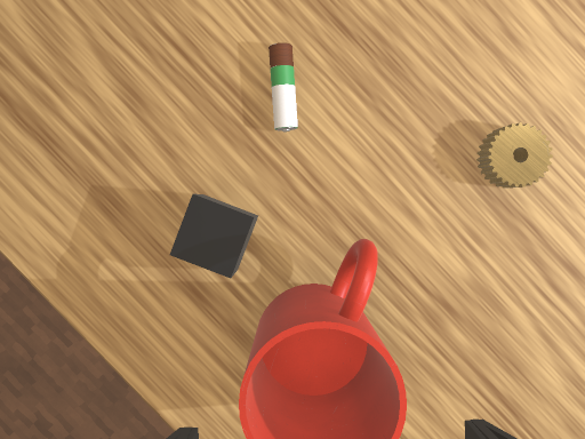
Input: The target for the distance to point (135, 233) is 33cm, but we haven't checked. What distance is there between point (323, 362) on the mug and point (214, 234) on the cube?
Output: Approx. 10.9cm.
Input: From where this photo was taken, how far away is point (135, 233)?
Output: Approx. 32cm.
